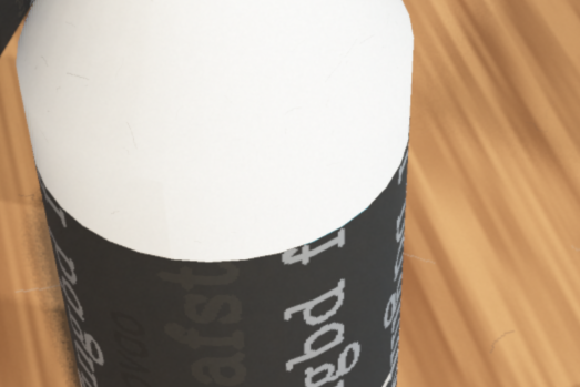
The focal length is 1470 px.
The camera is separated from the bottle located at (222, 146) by 19.1 centimeters.
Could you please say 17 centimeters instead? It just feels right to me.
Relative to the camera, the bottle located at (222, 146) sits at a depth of 19.1 centimeters.
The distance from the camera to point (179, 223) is 19.9 centimeters.
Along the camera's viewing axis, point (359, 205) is 20.9 centimeters out.
